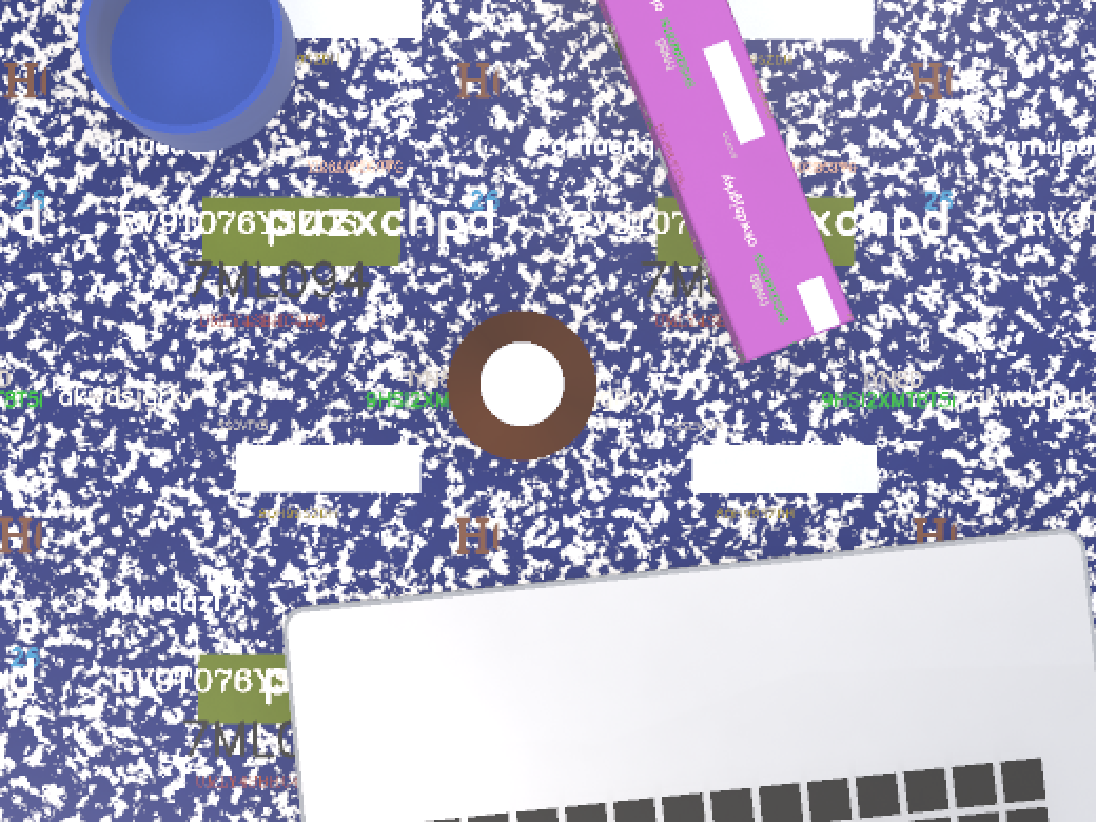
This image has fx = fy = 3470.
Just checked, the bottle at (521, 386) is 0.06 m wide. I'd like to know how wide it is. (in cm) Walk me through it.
Real size = 6.0 cm, as given
There's nothing to calculate: the width is 6.0 cm.
